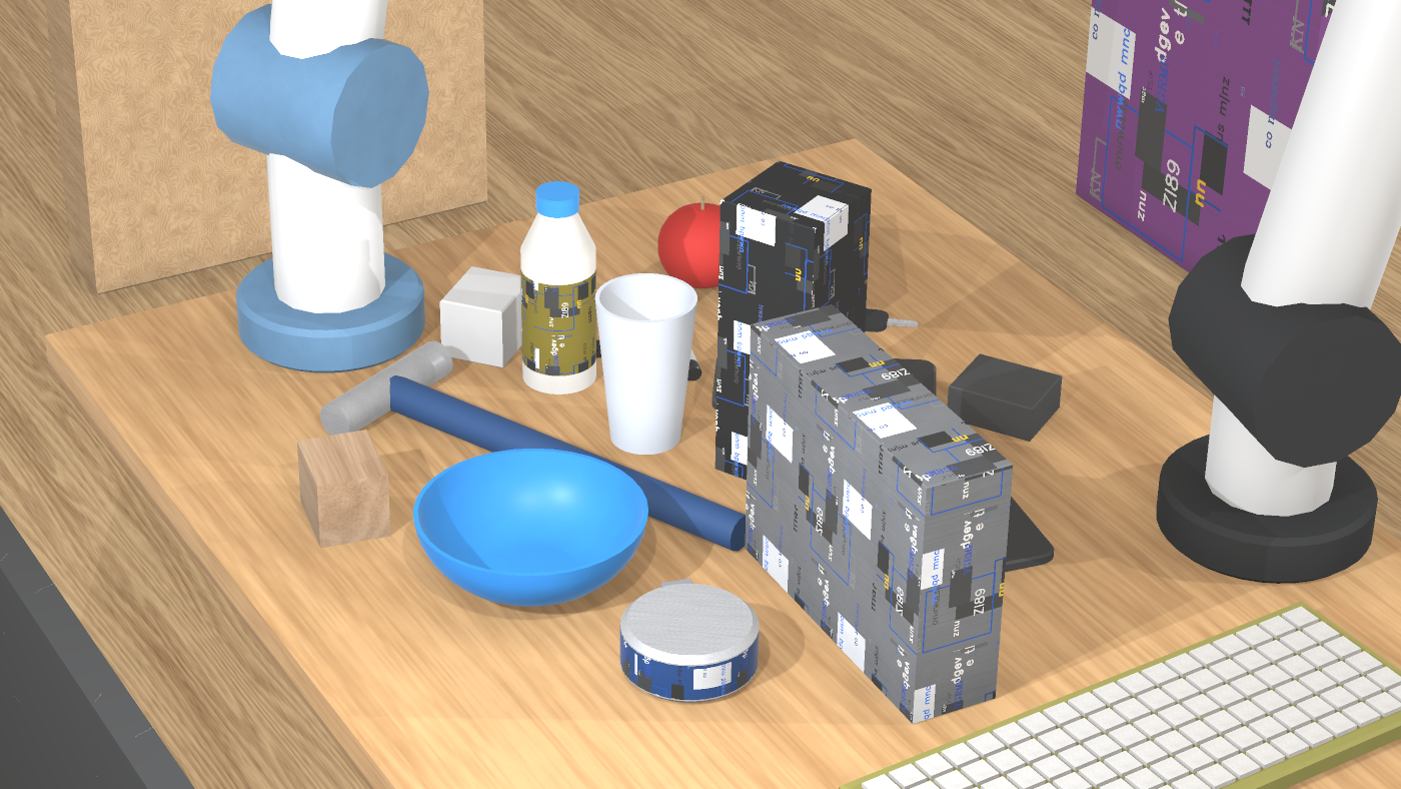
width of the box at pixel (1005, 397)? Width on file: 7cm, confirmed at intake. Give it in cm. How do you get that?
True size ~ 7.0 cm (your figure)
So the width is 7.0 cm.
